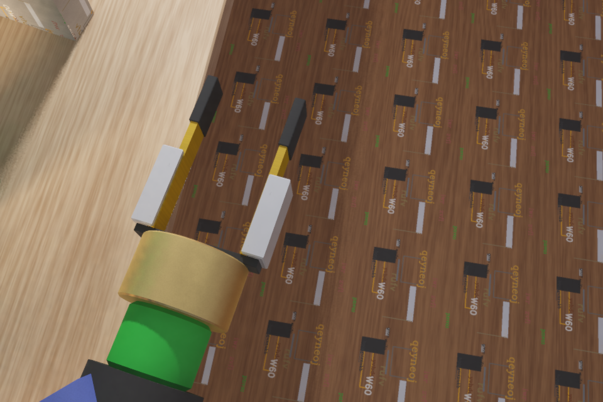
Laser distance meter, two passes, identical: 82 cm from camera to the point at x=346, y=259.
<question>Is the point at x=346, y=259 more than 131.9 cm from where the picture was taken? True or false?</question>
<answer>false</answer>
